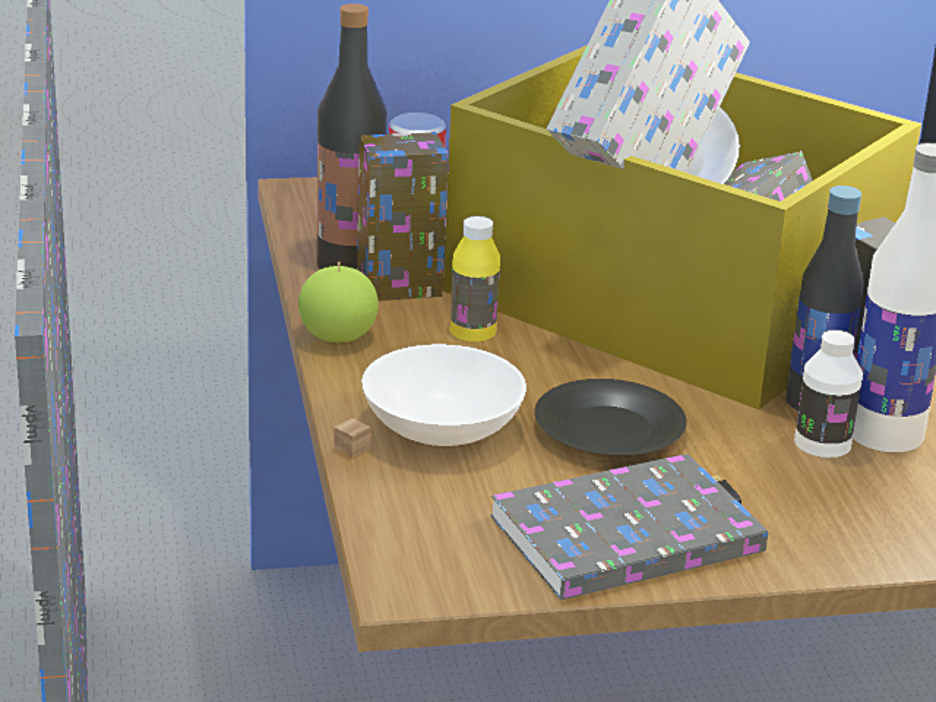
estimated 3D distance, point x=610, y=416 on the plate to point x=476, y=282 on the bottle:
0.21 metres
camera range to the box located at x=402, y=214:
2.1 metres
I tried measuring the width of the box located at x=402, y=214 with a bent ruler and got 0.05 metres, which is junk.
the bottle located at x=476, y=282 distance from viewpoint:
2.04 metres
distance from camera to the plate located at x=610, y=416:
1.94 metres
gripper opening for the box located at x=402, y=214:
0.09 metres
